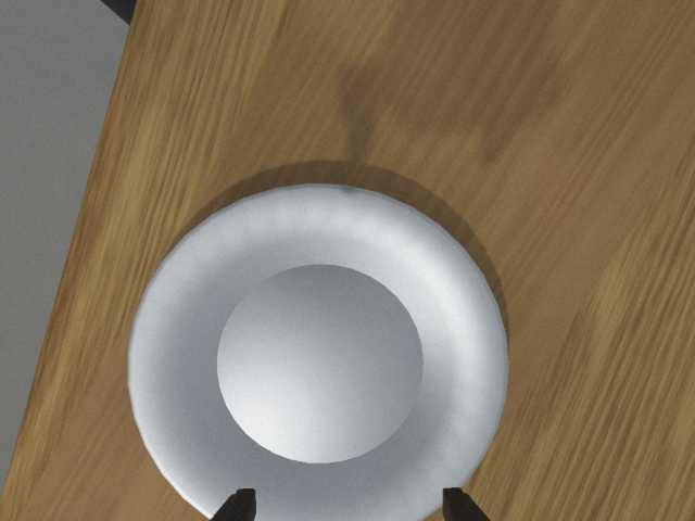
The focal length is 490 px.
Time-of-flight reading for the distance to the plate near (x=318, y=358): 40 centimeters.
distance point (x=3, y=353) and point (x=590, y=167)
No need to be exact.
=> 152 centimeters
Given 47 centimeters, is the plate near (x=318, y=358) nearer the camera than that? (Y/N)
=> Y
